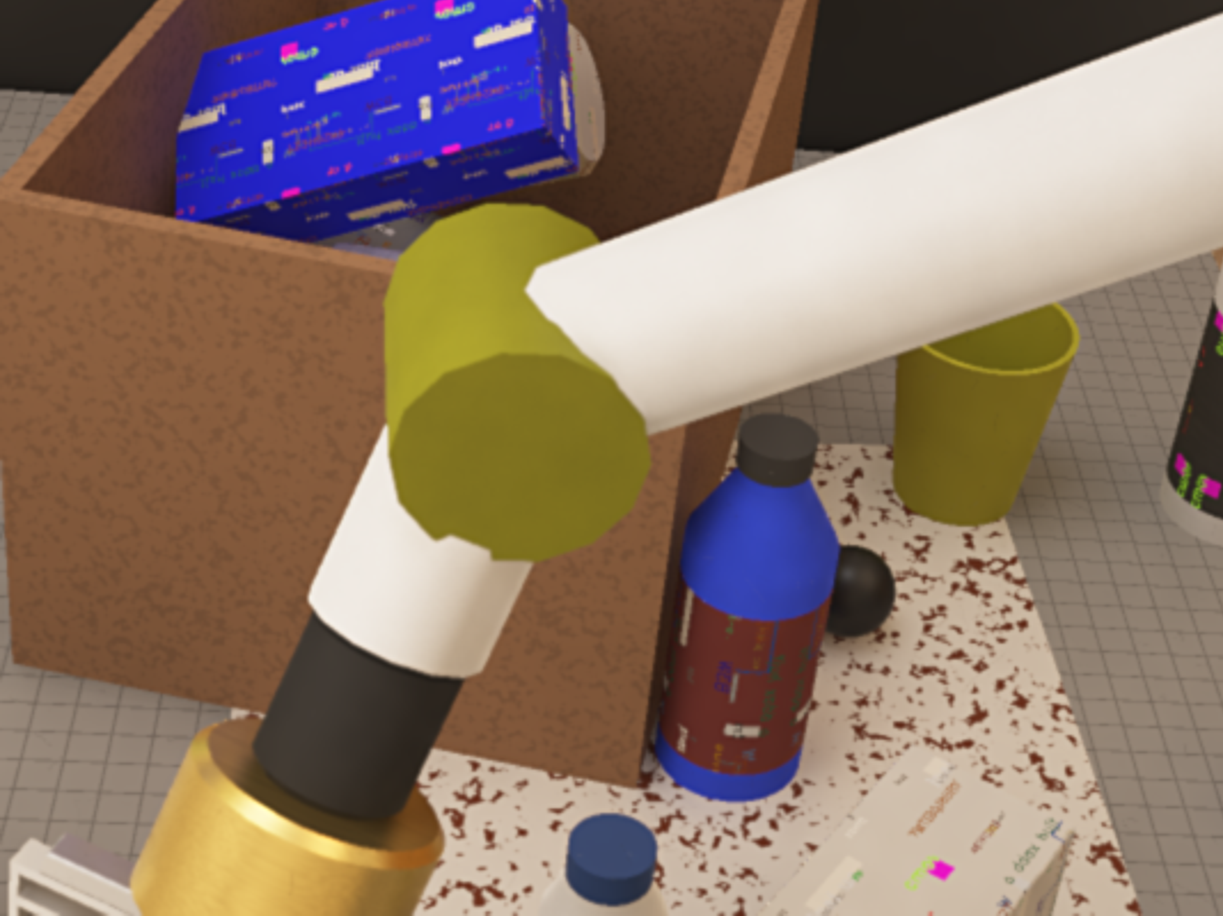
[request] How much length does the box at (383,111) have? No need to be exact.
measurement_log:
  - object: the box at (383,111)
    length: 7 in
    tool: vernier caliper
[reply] From what you told me, 7 in.
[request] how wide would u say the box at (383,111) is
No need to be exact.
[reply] 4 in wide.
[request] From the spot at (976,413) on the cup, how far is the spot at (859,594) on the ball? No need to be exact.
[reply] Straight line: 4 in.
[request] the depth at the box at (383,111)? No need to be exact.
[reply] The depth is 40 in.
